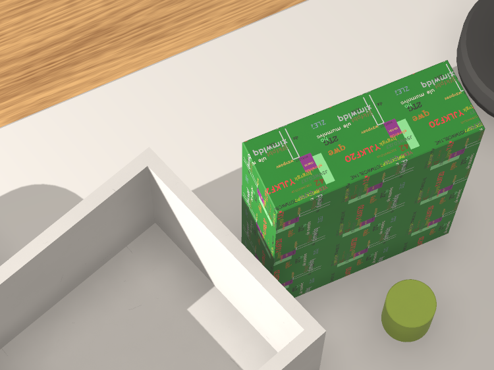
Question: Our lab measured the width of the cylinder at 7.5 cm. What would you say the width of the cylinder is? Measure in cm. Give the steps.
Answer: Actual size ≈ 7.5 cm (given)
Answer: 7.5 cm
